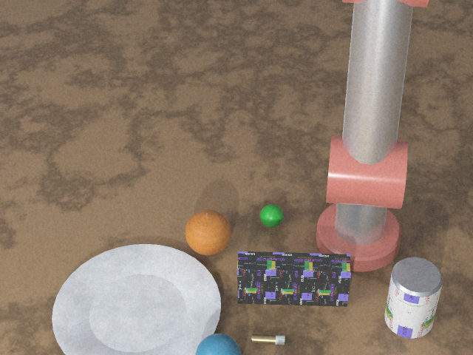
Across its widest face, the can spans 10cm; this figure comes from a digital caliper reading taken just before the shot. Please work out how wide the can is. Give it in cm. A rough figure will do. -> 10
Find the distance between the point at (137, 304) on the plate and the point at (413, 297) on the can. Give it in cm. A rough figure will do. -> 60
